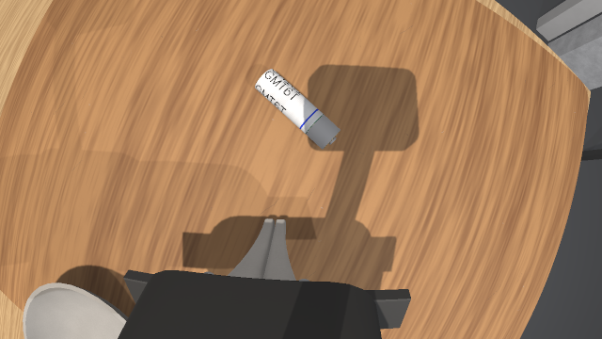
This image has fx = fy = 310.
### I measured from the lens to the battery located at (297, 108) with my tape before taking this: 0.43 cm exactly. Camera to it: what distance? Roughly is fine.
0.43 cm can't be right. It looks like about 16 cm.

